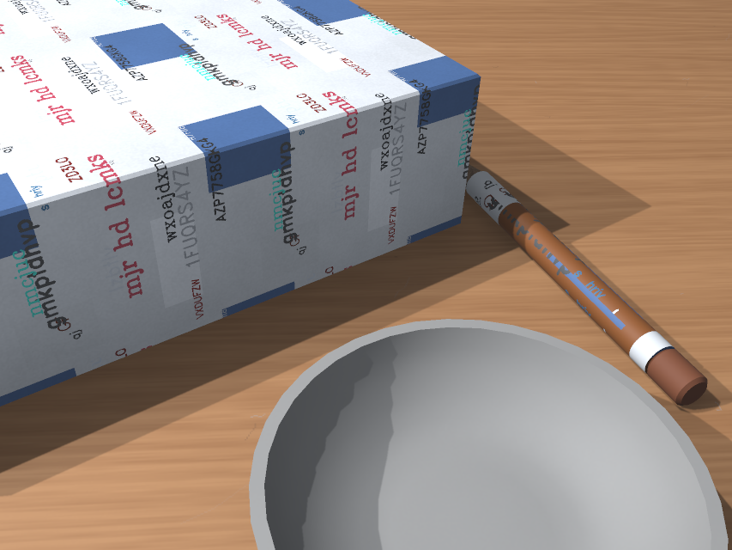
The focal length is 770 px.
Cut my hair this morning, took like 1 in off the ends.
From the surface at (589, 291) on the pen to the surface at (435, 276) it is 1.8 in.
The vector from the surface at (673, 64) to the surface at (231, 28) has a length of 9 in.
